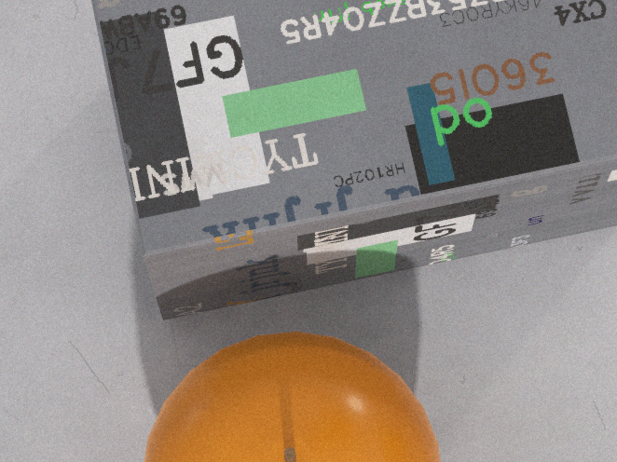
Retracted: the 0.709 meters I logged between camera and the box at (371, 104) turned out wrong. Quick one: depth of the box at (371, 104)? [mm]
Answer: Around 542 mm.
